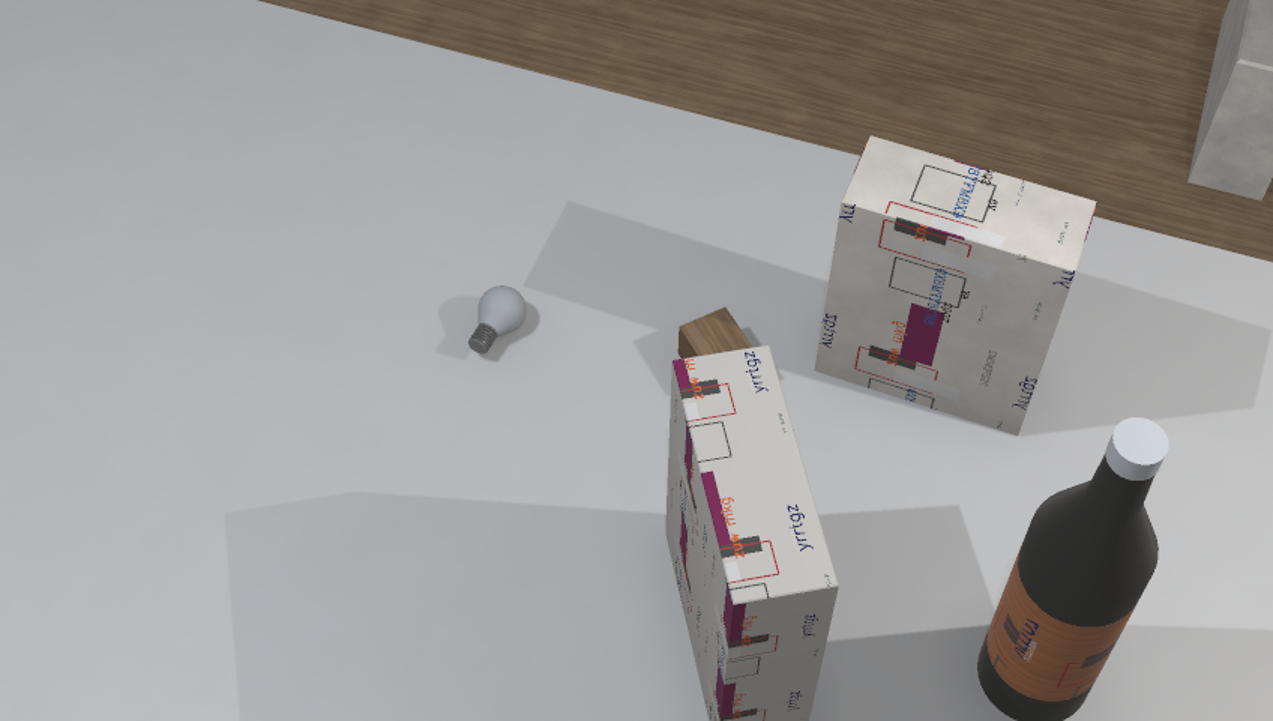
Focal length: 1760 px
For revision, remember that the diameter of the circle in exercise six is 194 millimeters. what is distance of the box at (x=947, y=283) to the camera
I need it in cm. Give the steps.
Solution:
Real size ≈ 15.8 cm
Opposite edges: (834, 248), (1059, 319)
Size in pixels = sqrt((1059 - 834)^2 + (319 - 248)^2) = 236 px
Depth = focal length * real size / size in pixels = 1760 * 15.8 / 236 = 117.8 cm
